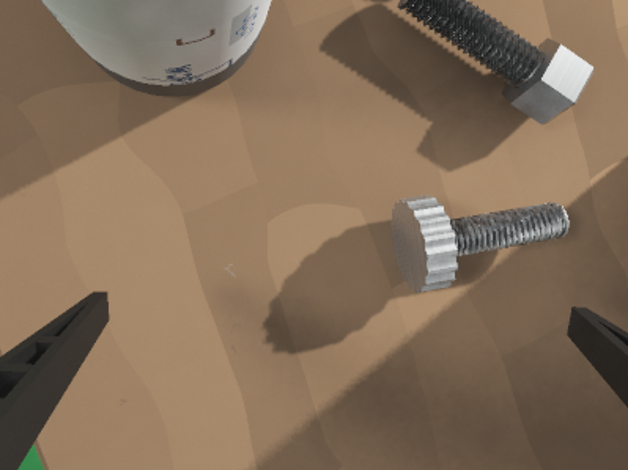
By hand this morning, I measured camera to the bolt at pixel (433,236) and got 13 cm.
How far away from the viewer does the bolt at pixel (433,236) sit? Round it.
13 cm
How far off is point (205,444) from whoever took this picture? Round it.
roughly 15 cm
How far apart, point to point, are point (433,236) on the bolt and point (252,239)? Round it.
roughly 5 cm
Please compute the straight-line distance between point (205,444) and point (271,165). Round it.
roughly 8 cm
